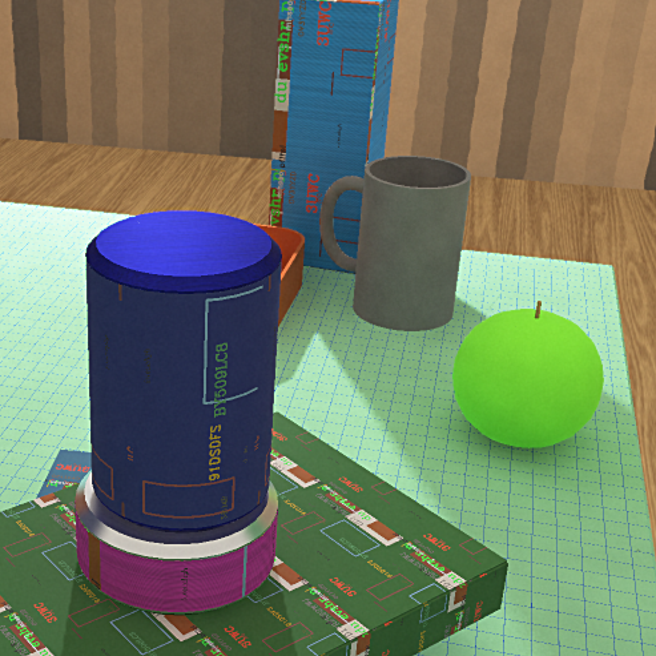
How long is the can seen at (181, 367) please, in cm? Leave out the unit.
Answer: 12.6
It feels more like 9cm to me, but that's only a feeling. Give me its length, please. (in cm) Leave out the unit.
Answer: 12.6
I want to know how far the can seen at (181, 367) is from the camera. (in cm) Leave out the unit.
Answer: 42.5
